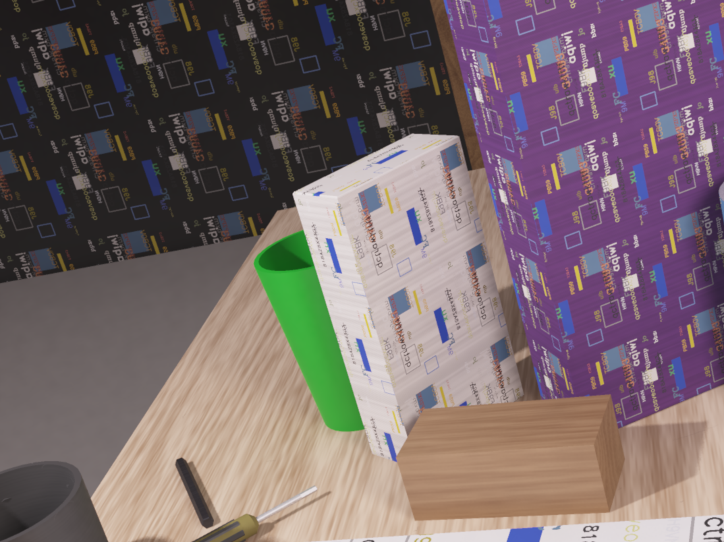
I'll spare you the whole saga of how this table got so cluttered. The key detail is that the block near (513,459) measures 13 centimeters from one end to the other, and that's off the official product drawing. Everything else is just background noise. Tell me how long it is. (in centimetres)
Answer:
13 centimeters.
